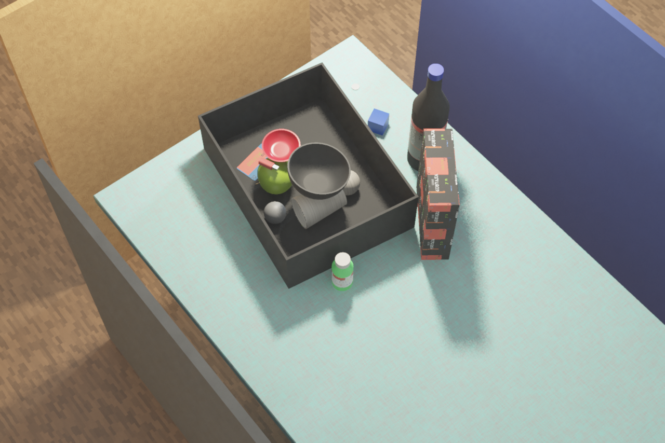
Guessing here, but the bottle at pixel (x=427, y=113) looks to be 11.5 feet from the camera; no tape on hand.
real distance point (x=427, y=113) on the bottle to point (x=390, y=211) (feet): 0.7
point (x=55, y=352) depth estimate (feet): 8.9
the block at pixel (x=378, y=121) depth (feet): 7.4
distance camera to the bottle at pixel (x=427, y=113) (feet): 6.8
